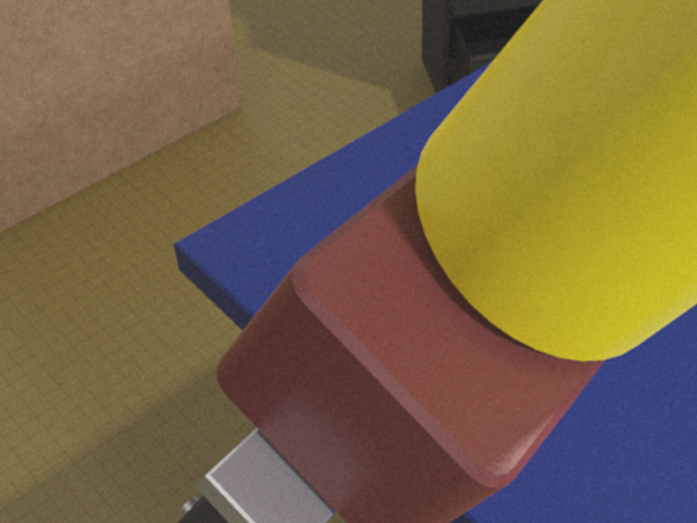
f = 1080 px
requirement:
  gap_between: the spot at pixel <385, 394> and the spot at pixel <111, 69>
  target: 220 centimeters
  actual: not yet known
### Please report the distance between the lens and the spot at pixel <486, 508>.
58.7 centimeters

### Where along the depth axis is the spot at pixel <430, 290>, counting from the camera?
16.6 centimeters

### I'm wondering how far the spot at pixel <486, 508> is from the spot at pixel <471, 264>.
45 centimeters

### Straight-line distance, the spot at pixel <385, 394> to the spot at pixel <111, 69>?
168.5 centimeters

